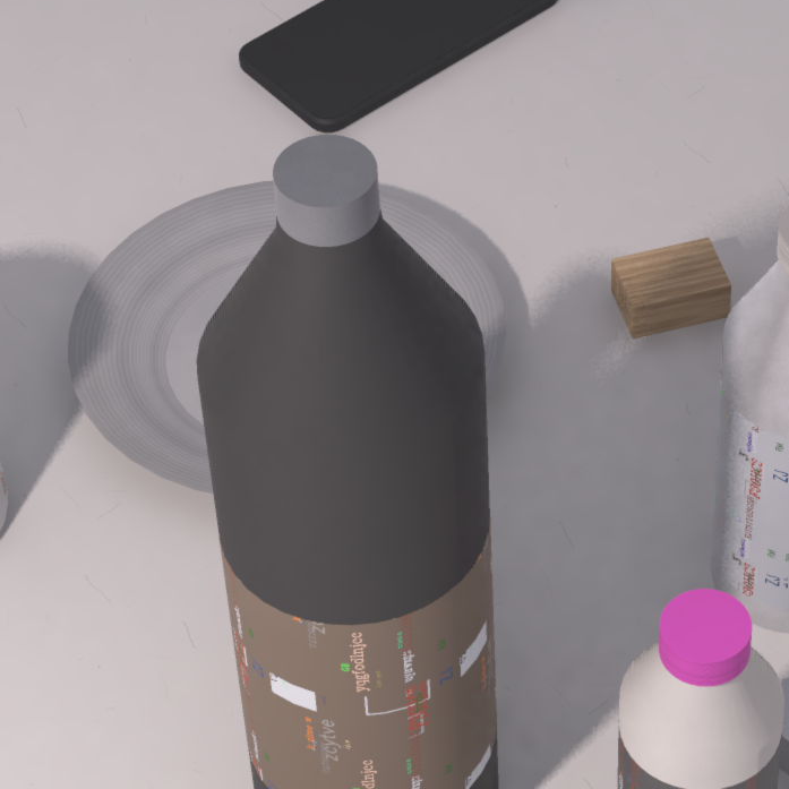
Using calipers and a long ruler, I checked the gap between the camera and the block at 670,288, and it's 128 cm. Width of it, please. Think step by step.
Depth ~ 128.0 cm, as given
Opposite edges: (616, 300), (726, 275)
Size in pixels = sqrt((726 - 616)**2 + (300 - 275)**2) = 113 px
Focal length ~ 3030 px
Physical size = depth * size in pixels / focal length = 128.0 * 113 / 3030 = 4.8 cm
